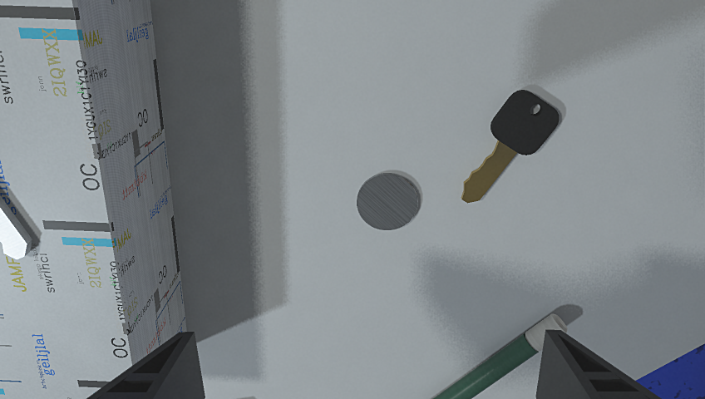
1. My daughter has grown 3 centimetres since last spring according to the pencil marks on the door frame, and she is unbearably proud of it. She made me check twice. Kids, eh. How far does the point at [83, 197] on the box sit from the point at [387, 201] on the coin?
Somewhere around 9.7 centimetres.
